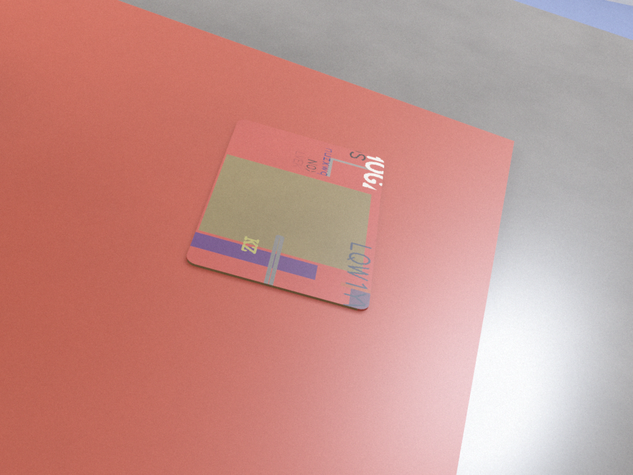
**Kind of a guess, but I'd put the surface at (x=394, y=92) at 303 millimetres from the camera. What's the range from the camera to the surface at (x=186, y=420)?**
Looks like 224 millimetres.

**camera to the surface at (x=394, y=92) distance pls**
Approximately 393 millimetres.

